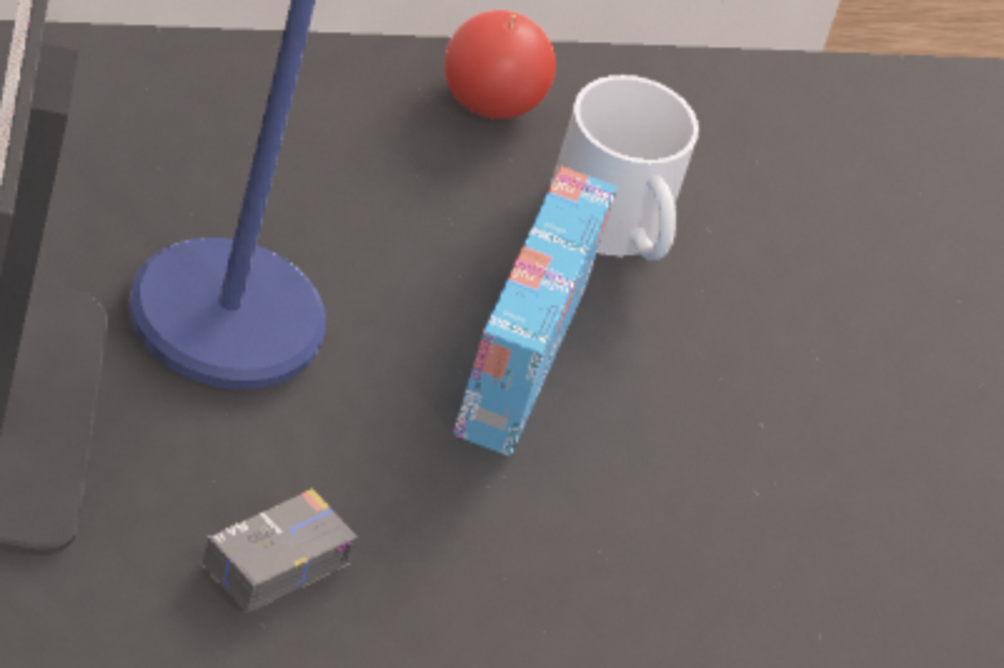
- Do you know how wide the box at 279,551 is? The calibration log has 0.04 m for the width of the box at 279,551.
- 0.04 m
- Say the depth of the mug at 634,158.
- approximately 2.69 m
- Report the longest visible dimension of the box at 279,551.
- approximately 0.07 m
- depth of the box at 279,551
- approximately 2.52 m
